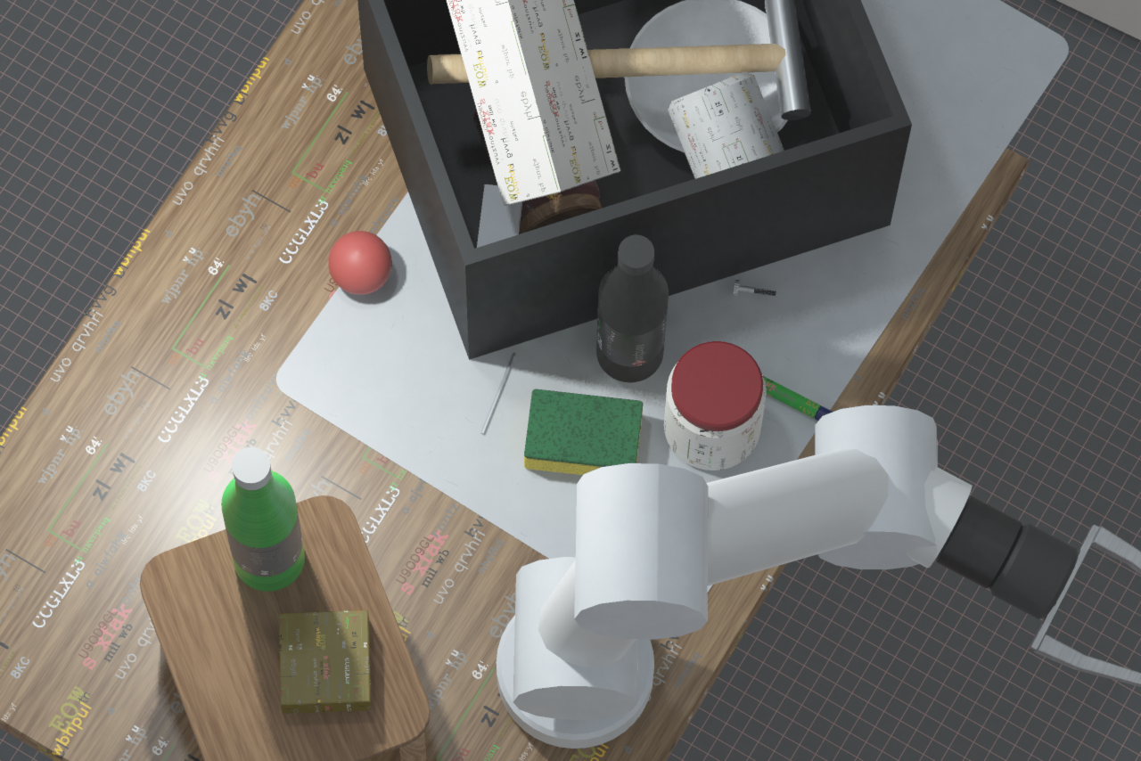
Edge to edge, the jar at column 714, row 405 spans 0.08 metres.
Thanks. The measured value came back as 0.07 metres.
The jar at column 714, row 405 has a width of 0.07 metres.
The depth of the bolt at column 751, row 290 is 3 metres.
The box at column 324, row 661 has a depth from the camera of 2.76 metres.
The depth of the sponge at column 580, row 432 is 2.93 metres.
